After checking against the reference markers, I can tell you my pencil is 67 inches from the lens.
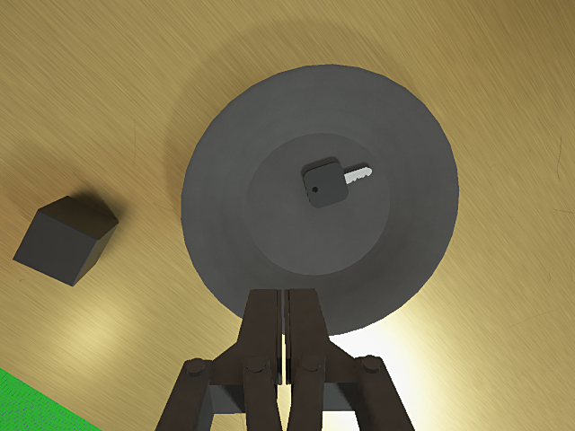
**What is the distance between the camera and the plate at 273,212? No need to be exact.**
9 inches from the camera.

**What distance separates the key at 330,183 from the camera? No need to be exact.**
Approximately 9 inches.

